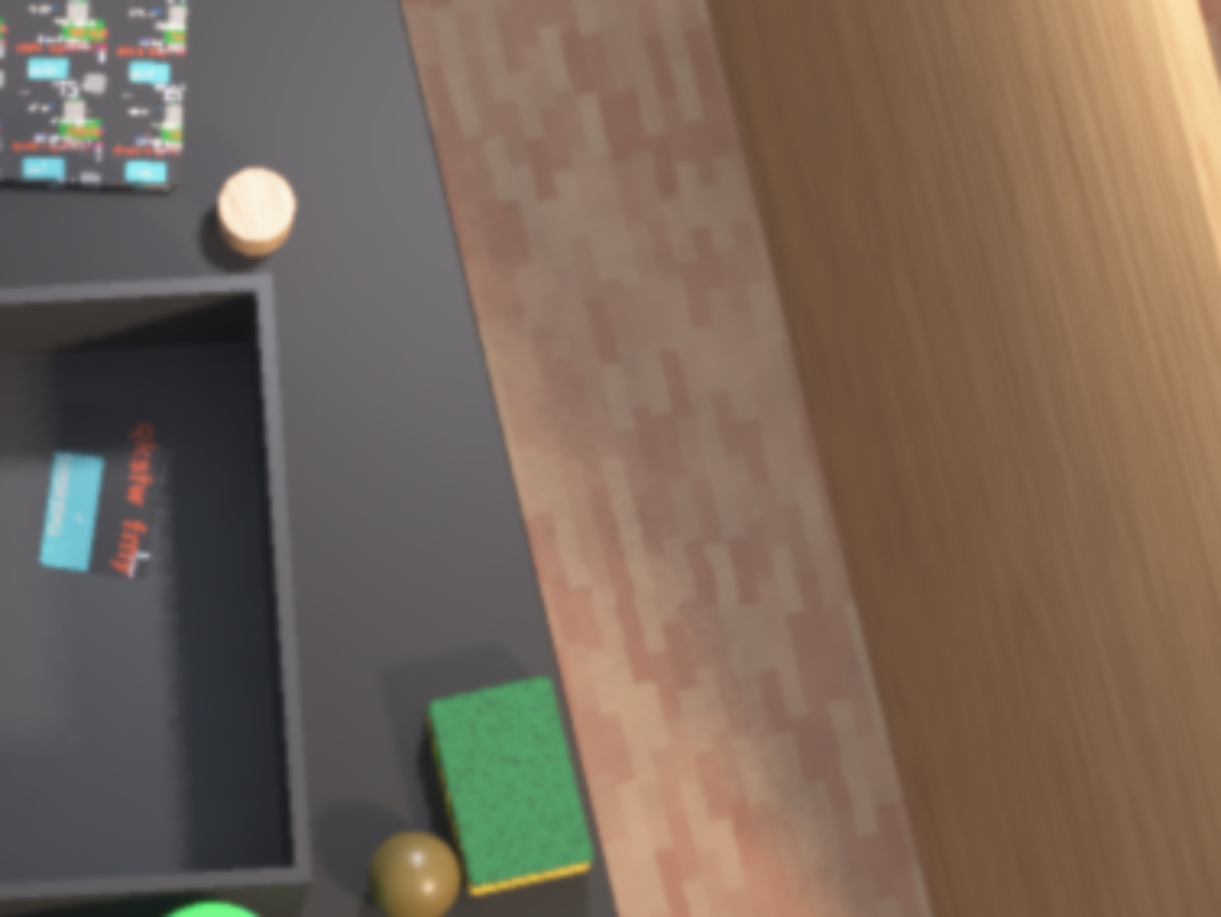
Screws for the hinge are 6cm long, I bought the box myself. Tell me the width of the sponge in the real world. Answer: I'd estimate 6cm.
